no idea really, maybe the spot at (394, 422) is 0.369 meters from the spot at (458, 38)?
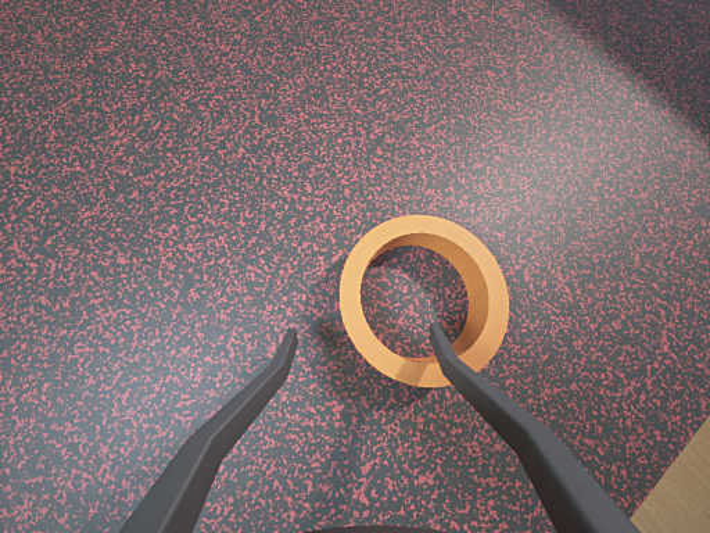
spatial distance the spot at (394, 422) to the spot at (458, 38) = 0.321 meters.
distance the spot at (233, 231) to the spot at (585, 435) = 0.261 meters.
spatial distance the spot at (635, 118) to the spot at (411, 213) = 0.224 meters.
